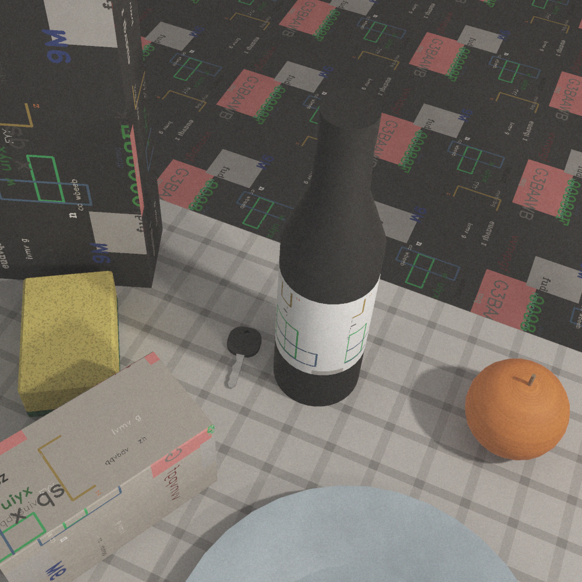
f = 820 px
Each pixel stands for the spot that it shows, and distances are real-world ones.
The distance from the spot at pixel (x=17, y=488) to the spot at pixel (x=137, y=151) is 21.5 cm.
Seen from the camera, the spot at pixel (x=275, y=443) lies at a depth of 53.8 cm.
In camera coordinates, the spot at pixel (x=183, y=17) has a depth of 184.4 cm.
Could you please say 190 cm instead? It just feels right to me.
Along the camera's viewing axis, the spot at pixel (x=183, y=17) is 184.4 cm out.
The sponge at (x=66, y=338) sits 54.1 cm from the camera.
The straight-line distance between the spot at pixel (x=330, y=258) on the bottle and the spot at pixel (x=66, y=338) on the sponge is 20.3 cm.
